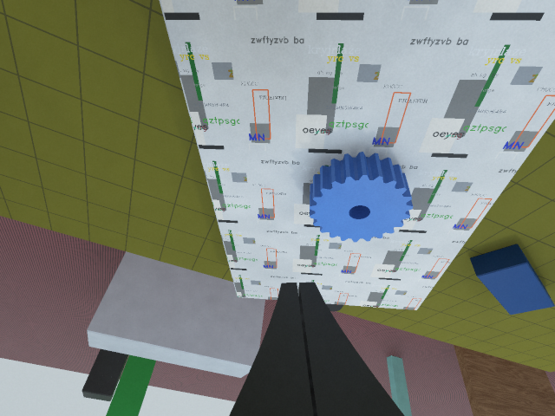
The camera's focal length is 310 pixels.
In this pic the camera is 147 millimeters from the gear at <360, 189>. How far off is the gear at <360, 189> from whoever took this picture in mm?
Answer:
147
